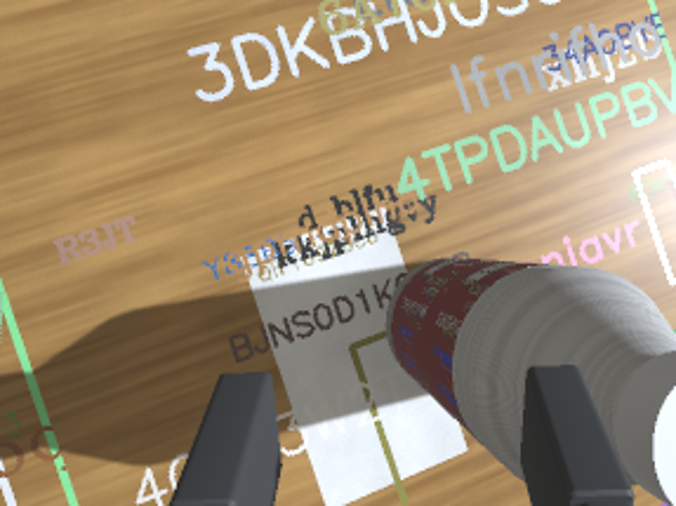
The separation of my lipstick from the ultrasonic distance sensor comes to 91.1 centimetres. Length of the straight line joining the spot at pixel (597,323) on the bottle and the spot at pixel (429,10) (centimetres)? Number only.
20.3
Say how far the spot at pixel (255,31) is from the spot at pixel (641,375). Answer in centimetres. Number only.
23.1
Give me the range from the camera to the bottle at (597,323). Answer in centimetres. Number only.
14.5
